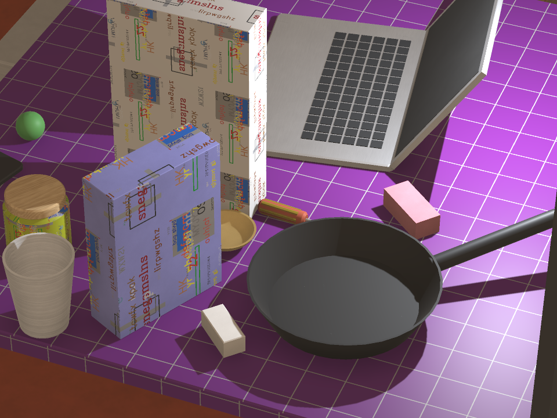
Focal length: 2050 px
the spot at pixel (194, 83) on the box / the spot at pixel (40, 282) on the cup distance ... 0.33m
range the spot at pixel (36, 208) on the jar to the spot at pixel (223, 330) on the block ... 0.28m
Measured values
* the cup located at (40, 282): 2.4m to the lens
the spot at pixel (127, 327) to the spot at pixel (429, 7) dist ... 0.83m
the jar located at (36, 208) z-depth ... 2.52m
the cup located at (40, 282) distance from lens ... 2.4m
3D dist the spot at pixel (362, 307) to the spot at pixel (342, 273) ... 0.07m
